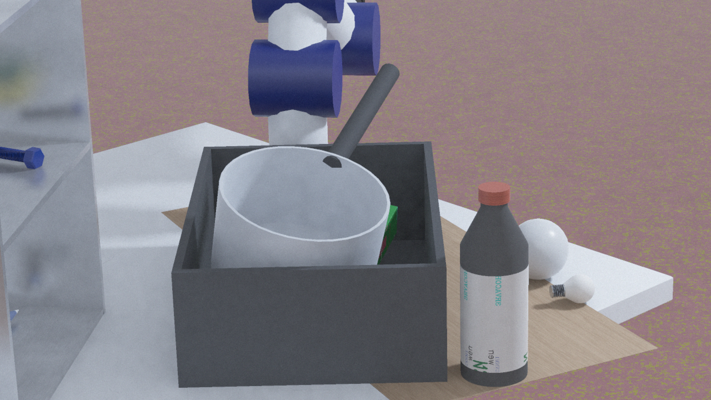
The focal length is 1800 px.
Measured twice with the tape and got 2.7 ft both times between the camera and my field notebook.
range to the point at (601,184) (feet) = 16
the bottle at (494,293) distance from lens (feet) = 5.5
